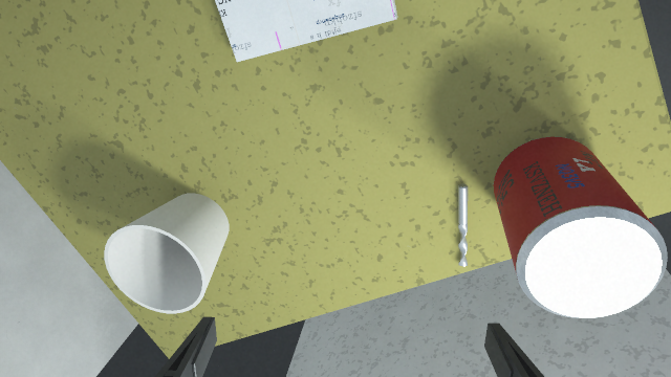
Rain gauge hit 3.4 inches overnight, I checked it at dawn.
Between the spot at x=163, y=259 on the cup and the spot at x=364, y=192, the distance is 7.5 inches.
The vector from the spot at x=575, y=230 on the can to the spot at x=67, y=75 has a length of 15.3 inches.
